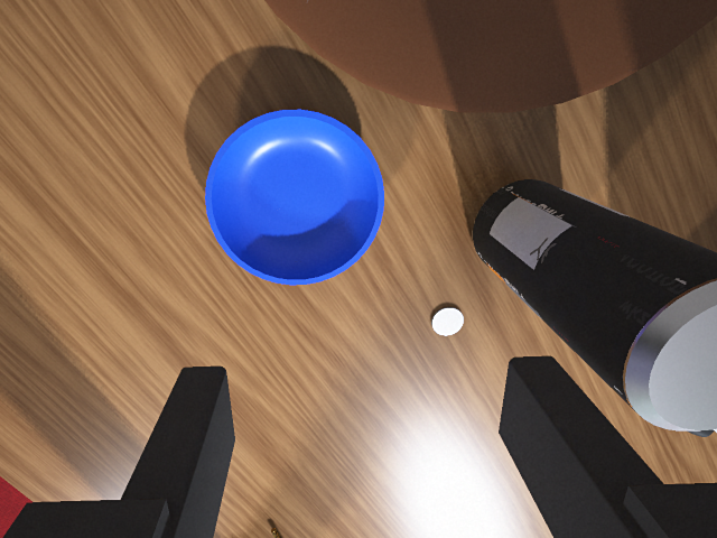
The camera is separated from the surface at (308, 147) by 225 mm.
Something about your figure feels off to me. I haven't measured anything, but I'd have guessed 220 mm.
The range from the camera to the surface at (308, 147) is 225 mm.
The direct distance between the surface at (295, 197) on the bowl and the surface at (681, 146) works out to 204 mm.
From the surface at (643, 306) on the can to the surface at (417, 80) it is 128 mm.
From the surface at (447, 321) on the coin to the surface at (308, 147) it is 130 mm.
